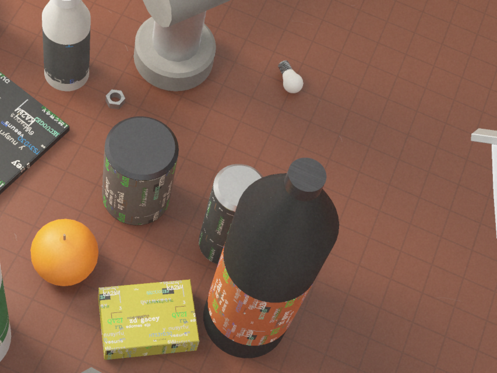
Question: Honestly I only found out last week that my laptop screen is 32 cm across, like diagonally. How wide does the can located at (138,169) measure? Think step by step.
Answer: Distance from the camera ~ 98.8 cm
Edges: (103, 168), (174, 173)
Size in pixels = sqrt((174 - 103)**2 + (173 - 168)**2) = 71 px
Focal length ~ 980 px
True size = distance from the camera * size in pixels / focal length = 98.8 * 71 / 980 = 7.2 cm
